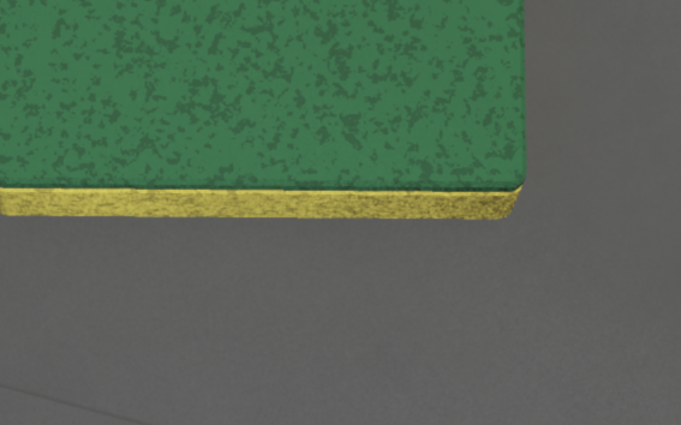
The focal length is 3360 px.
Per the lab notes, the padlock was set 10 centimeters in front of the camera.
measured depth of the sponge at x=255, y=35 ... 67.2 centimeters
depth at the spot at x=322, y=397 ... 68.6 centimeters
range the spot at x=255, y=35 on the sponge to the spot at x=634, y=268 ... 9.4 centimeters
